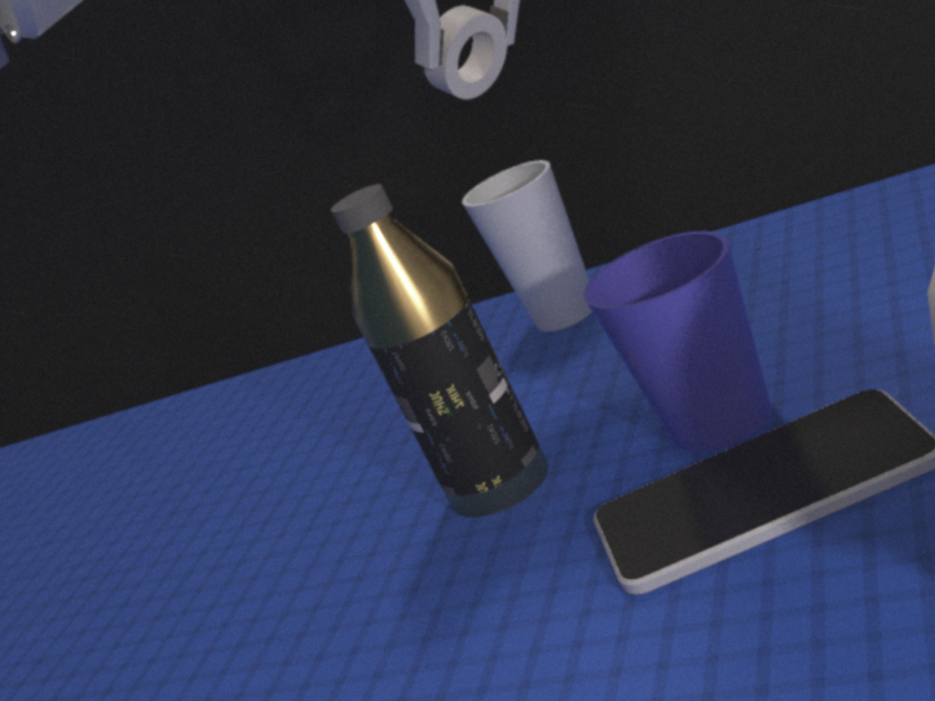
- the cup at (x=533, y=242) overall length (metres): 0.121
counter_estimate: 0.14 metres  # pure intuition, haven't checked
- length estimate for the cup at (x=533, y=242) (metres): 0.121
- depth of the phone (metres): 0.559
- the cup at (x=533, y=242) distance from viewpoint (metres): 0.828
